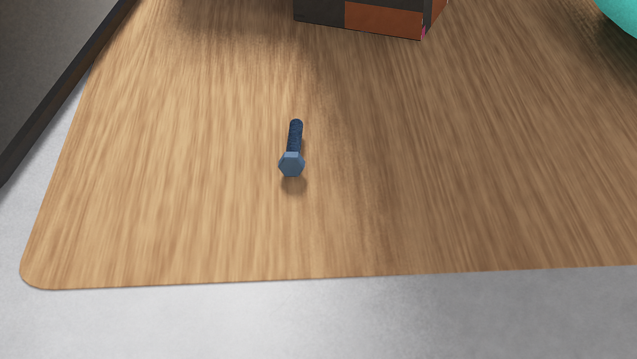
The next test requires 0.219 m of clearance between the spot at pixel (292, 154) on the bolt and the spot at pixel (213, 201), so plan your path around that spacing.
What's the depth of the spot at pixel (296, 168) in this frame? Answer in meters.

0.278

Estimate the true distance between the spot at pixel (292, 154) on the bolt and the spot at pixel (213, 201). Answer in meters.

0.031

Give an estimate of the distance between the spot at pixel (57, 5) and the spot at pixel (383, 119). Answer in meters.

0.164

